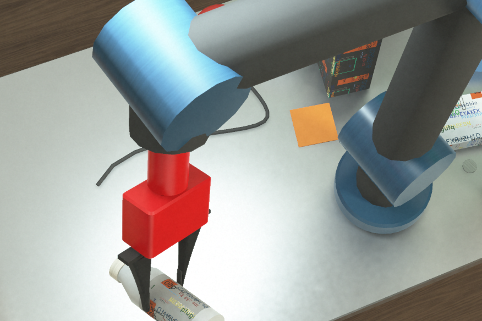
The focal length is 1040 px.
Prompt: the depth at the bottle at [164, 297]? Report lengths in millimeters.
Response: 1141 mm.

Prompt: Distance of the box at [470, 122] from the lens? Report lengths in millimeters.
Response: 1508 mm.

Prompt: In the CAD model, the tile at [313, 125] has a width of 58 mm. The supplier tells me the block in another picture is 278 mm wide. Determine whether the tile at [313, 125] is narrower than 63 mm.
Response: Yes.

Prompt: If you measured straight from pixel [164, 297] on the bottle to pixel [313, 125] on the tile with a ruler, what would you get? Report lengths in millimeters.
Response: 450 mm.

